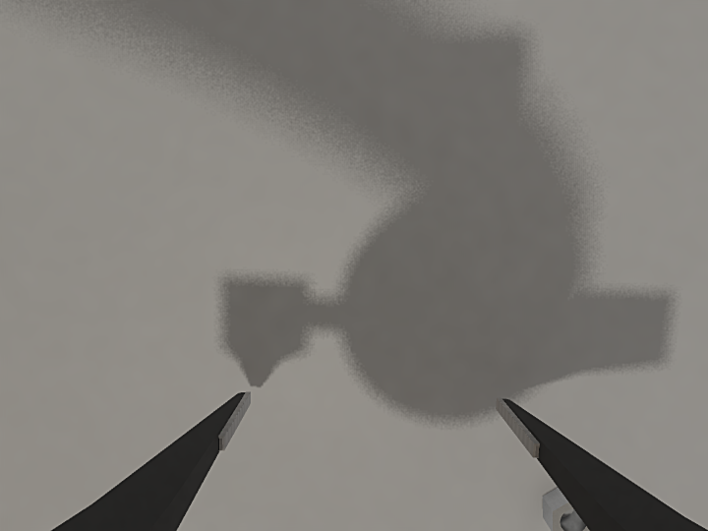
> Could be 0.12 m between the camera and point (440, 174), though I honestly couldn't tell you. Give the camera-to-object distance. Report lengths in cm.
14.3
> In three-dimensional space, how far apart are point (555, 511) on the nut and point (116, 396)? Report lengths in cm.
17.8
